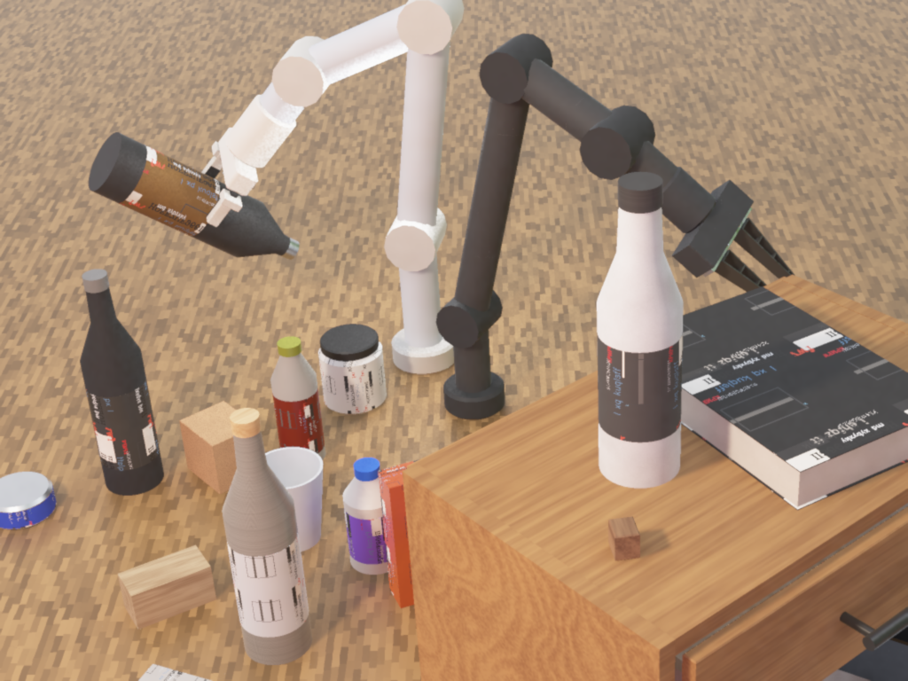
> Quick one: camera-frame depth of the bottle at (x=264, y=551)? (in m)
The depth is 1.61 metres.
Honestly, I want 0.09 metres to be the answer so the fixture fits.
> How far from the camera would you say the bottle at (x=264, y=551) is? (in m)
1.61 metres or so.
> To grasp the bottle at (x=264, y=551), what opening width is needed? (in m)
Just about 0.07 metres.
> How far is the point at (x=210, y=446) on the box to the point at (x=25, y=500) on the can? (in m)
About 0.24 metres.
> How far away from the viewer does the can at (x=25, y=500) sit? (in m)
Its depth is about 1.93 metres.
